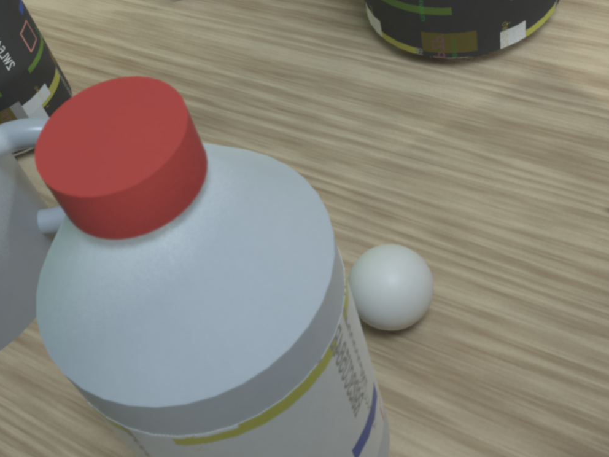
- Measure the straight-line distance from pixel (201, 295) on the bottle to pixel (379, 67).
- From pixel (201, 295) on the bottle to pixel (379, 67) it is 0.215 meters.
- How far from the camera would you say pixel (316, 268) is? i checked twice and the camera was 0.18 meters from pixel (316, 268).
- The depth of pixel (316, 268) is 0.18 meters.
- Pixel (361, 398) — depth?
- The camera is separated from pixel (361, 398) by 0.218 meters.
